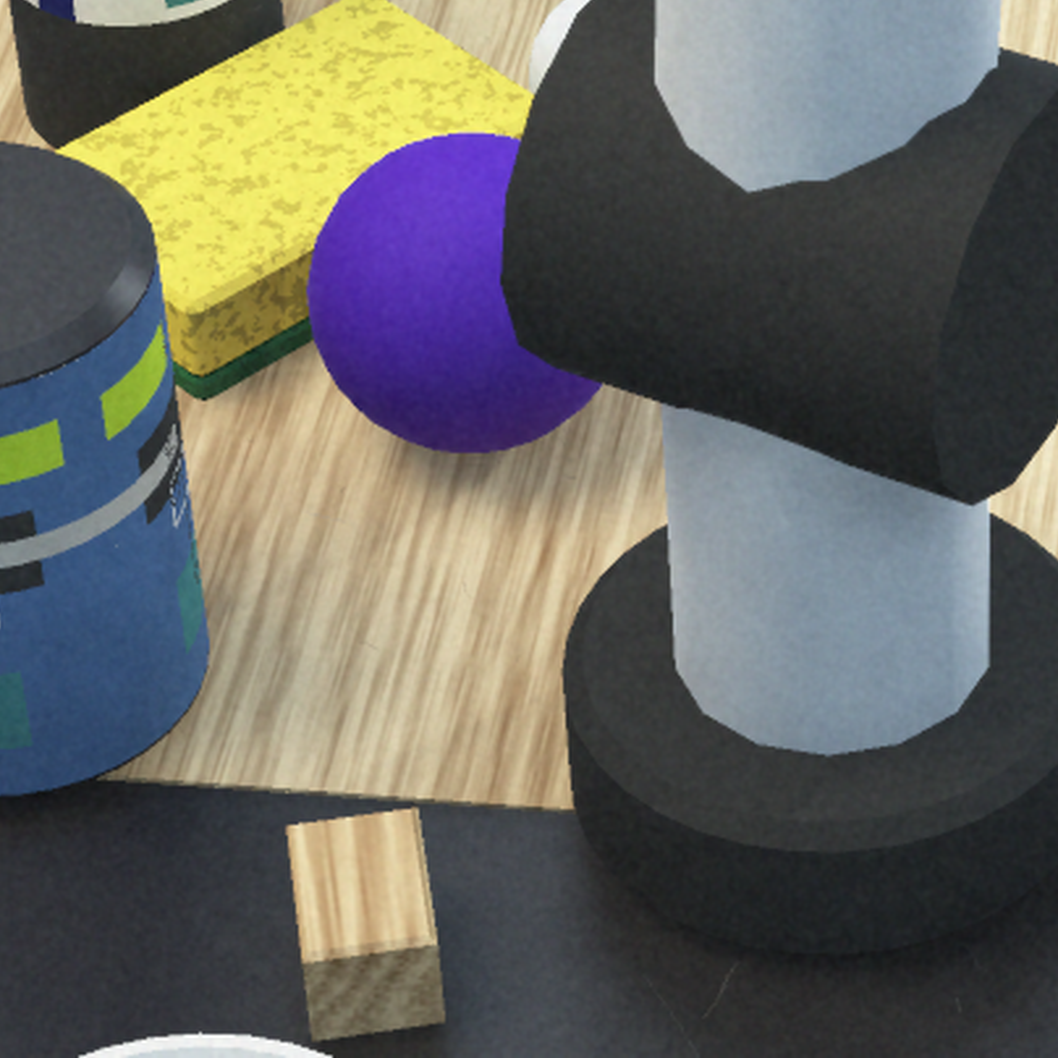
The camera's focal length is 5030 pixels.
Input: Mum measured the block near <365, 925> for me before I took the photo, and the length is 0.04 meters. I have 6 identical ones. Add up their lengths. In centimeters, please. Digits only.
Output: 24
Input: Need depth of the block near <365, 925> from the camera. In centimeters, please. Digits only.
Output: 92.6
